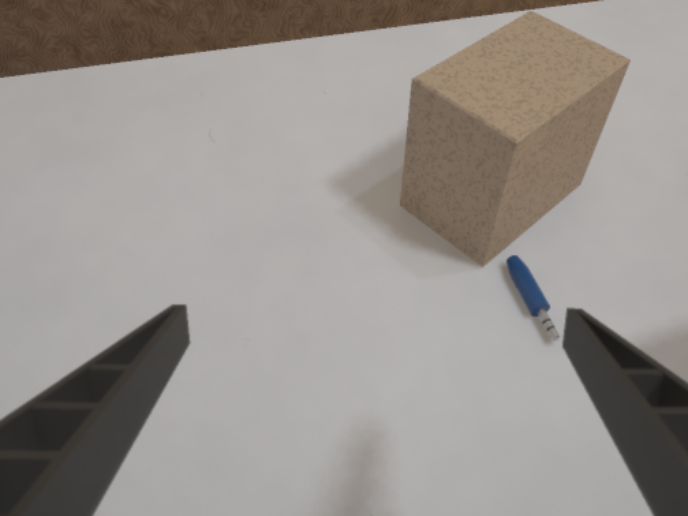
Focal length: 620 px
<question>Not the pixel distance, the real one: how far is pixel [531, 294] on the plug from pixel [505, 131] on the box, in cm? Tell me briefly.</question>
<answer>About 7 centimeters.</answer>
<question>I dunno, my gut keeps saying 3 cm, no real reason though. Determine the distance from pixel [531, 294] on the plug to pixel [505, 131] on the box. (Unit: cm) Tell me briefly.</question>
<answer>Somewhere around 7 centimeters.</answer>
